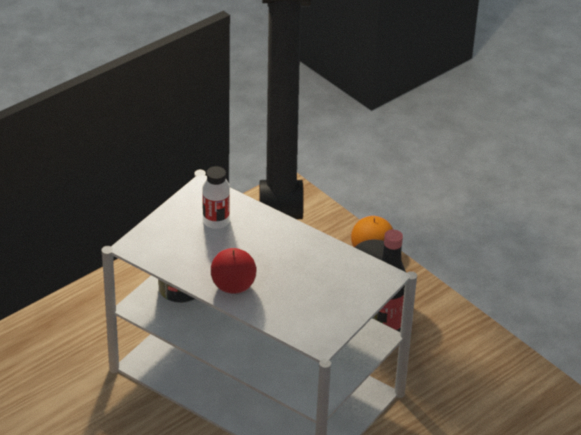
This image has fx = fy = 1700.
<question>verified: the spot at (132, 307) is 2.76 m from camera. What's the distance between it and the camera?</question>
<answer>2.76 m</answer>
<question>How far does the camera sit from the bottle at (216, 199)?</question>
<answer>approximately 2.67 m</answer>
